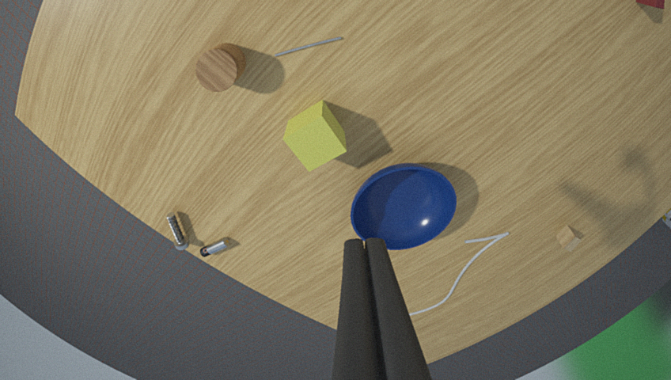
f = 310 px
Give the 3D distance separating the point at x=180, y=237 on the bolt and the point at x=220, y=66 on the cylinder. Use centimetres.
~25.2cm
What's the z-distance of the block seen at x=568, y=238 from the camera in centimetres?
~39.6cm
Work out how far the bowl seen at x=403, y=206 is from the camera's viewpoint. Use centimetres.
~36.6cm
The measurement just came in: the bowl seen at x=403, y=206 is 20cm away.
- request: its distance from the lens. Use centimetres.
20cm
